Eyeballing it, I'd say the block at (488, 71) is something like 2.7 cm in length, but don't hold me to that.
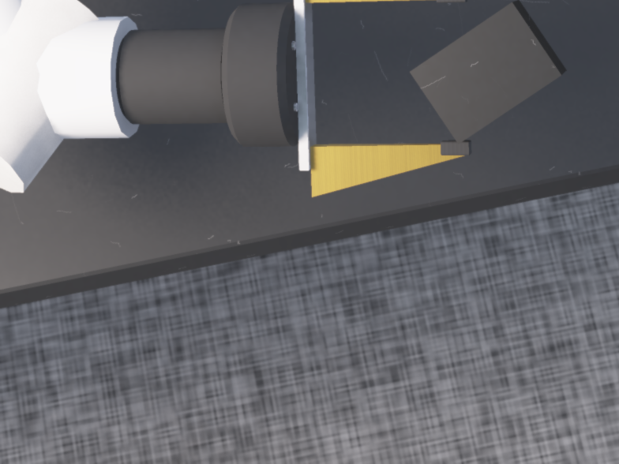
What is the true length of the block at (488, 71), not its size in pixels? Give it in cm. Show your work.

Depth ~ 107.4 cm
Endpoints: (434, 107), (542, 34)
Size in the image = sqrt((542 - 434)**2 + (107 - 34)**2) = 130 px
Focal length ~ 1980 px
Physical size = depth * size in the image / focal length = 107.4 * 130 / 1980 = 7.1 cm
